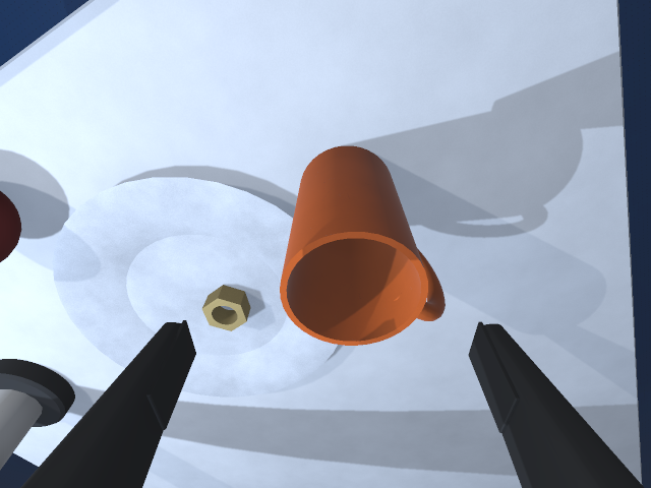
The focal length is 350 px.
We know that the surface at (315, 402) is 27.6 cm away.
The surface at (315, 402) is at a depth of 27.6 cm.
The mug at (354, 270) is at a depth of 15.8 cm.
